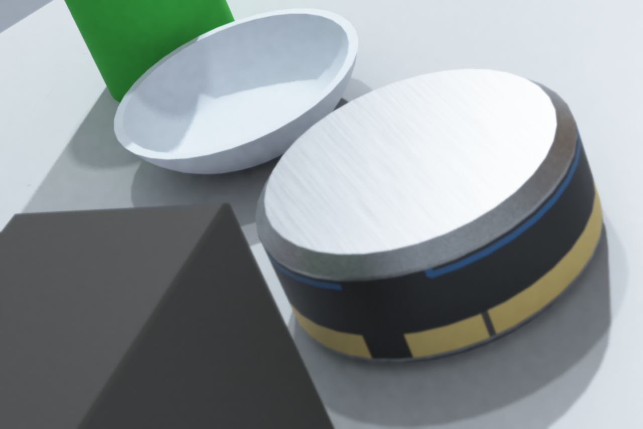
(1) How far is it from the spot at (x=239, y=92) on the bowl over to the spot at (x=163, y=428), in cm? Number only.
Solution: 23.8
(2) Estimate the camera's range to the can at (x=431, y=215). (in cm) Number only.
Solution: 39
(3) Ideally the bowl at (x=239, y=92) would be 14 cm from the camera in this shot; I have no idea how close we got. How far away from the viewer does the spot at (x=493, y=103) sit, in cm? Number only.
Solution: 42.1
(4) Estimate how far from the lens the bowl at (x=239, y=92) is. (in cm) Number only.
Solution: 54.1
